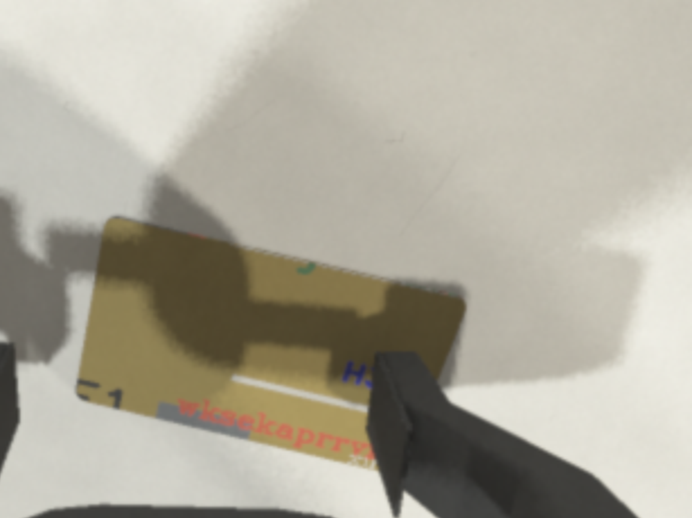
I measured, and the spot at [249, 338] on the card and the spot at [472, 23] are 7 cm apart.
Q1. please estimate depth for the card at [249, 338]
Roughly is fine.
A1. about 13 cm

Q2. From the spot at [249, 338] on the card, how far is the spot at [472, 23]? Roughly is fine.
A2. 7 cm

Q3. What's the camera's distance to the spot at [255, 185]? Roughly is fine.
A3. about 12 cm

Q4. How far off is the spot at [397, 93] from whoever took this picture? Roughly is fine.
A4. about 11 cm

